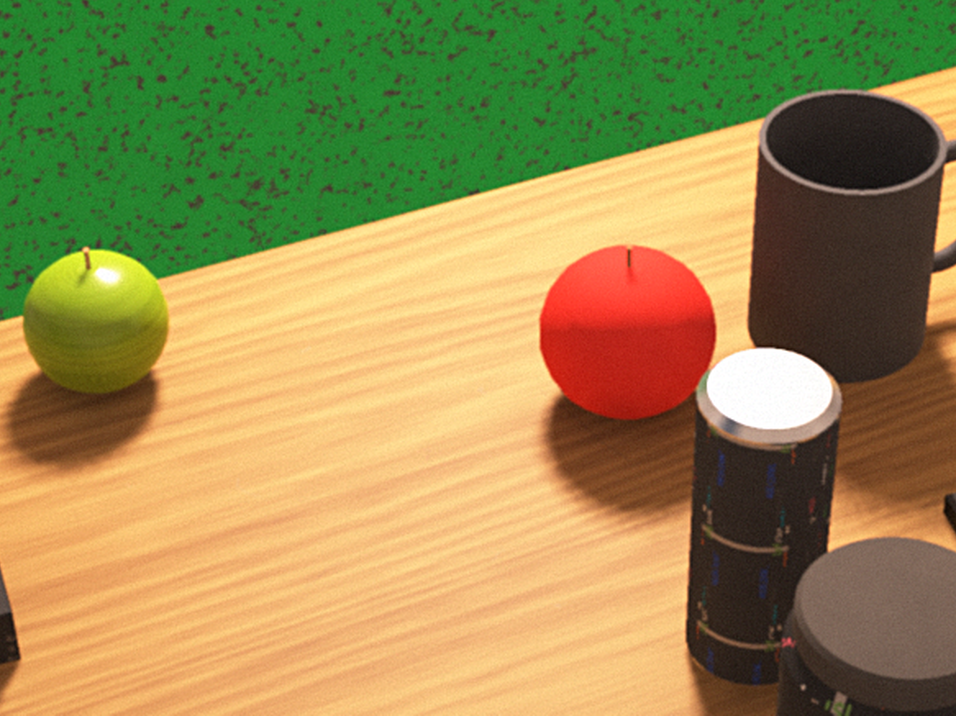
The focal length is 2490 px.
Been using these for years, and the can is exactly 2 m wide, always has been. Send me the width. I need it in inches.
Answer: 2 m can't be right. It looks like about 2 inches.
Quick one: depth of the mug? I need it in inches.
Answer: 42.4 inches
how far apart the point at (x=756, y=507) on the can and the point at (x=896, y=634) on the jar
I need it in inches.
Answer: 4.1 inches
